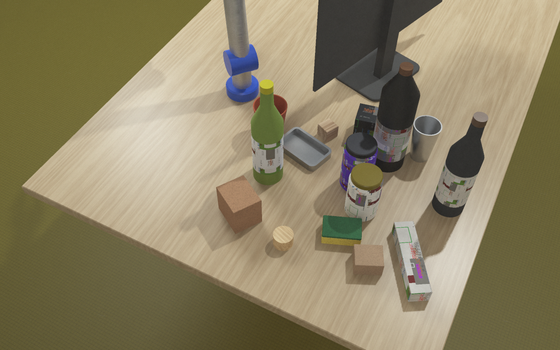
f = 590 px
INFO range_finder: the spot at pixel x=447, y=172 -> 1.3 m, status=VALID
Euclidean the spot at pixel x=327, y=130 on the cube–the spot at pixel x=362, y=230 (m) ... 0.3
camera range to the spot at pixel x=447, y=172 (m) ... 1.3
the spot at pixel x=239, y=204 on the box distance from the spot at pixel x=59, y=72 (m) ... 1.9
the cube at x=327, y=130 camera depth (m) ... 1.5
